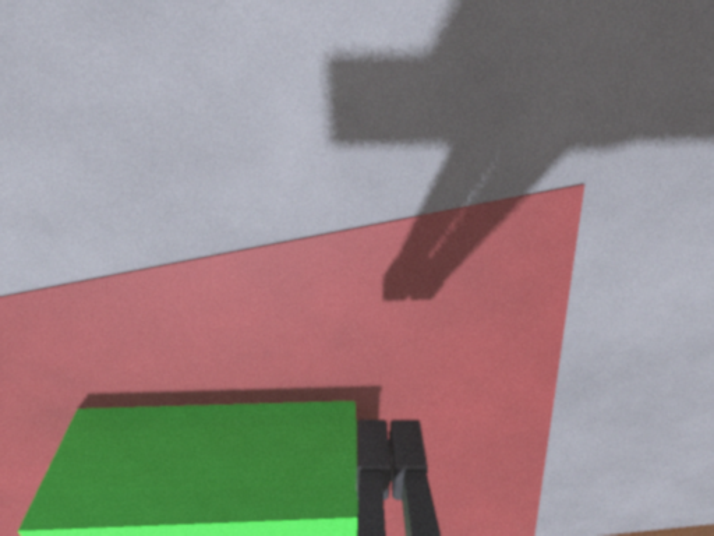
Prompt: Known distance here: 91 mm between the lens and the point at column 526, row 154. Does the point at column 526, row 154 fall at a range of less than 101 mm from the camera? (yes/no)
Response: yes

